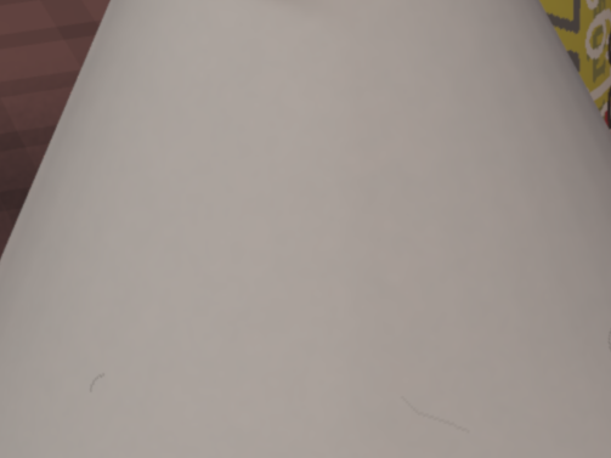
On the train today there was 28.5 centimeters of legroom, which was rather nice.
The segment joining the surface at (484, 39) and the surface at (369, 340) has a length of 2.1 centimeters.
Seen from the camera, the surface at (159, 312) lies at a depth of 15.3 centimeters.
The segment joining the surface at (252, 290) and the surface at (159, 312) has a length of 0.7 centimeters.
